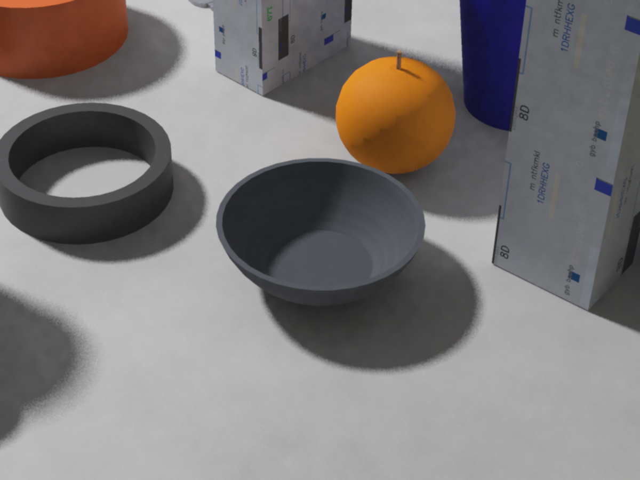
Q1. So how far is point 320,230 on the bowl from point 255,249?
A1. about 0.038 m

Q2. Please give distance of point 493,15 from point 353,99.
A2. about 0.088 m

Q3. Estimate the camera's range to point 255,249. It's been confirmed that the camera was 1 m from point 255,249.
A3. 1 m

